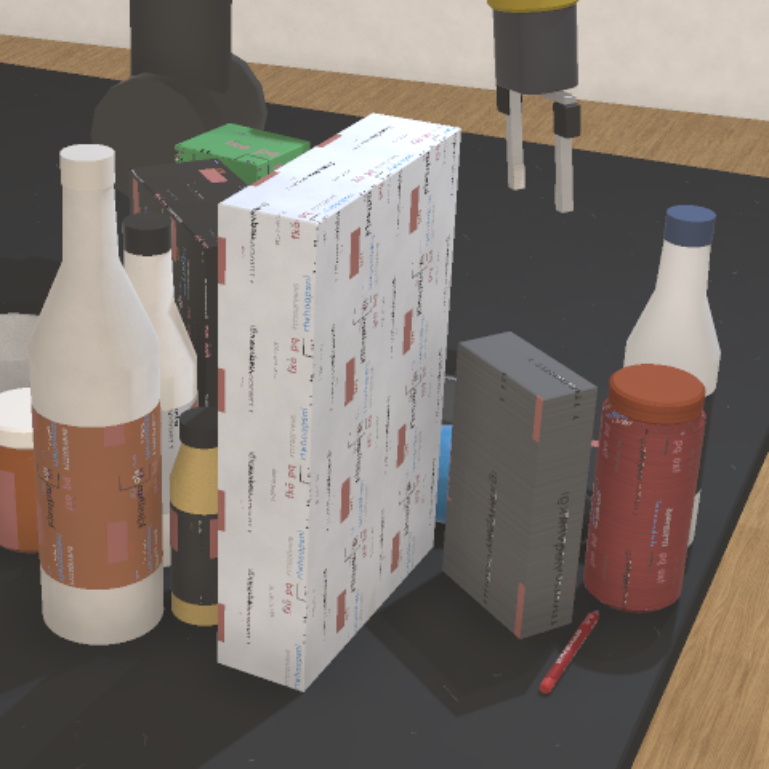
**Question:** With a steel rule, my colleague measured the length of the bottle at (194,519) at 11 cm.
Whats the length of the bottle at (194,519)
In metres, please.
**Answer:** 0.11 m end to end.

